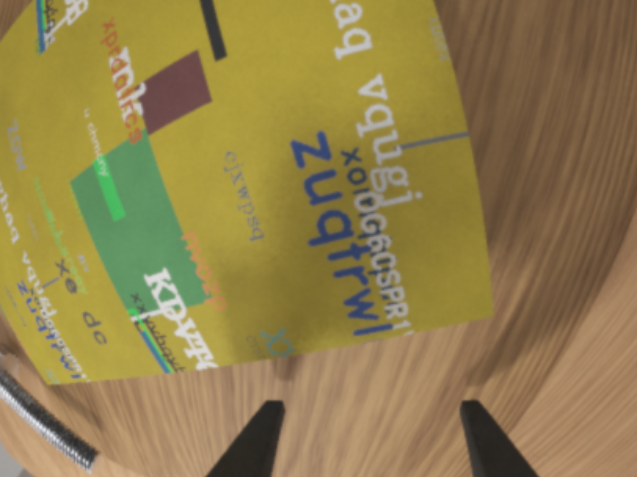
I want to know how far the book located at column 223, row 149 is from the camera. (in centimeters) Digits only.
7.9
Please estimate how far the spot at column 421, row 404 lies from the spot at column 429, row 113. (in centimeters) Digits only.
11
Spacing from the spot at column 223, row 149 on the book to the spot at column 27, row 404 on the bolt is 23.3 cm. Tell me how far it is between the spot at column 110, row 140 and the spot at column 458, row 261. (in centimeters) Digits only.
10.2
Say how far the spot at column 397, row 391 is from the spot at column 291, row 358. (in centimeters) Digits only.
4.4
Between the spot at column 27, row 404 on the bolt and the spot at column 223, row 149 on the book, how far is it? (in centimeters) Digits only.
23.3
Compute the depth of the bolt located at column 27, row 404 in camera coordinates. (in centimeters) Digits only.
15.1
